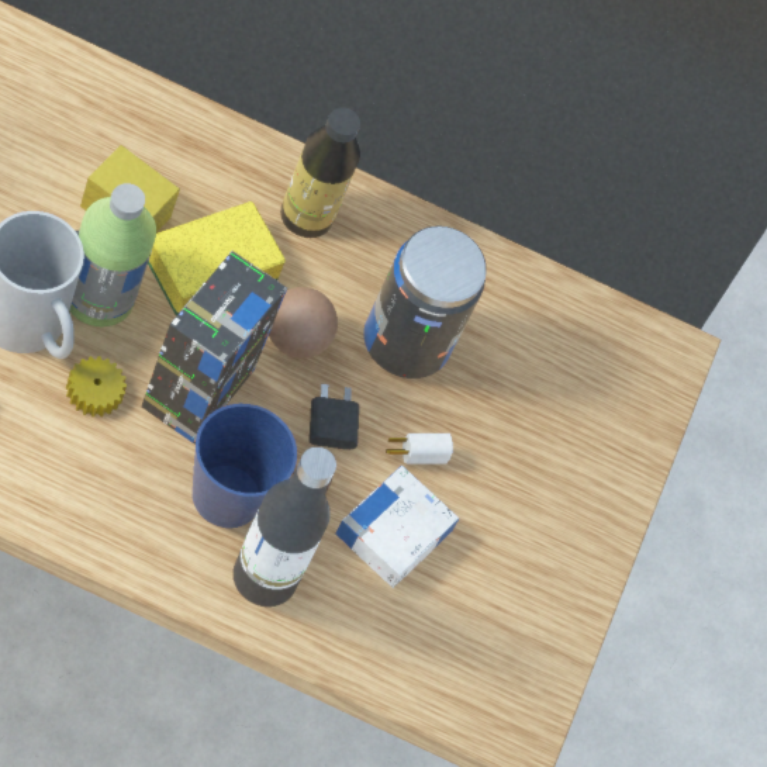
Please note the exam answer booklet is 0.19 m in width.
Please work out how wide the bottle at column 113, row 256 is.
~0.06 m
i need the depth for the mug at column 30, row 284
~2.84 m
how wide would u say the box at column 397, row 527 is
~0.09 m
